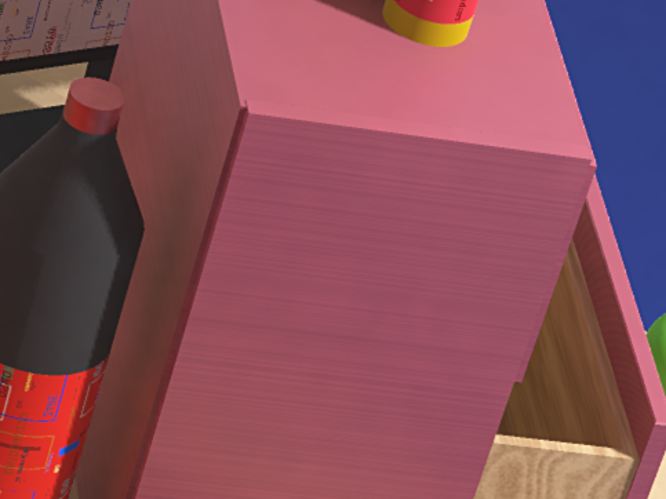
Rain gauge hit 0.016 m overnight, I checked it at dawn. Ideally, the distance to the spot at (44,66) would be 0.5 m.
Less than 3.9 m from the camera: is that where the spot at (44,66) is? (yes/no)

Yes

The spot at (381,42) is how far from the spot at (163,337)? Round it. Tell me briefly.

approx 0.2 m

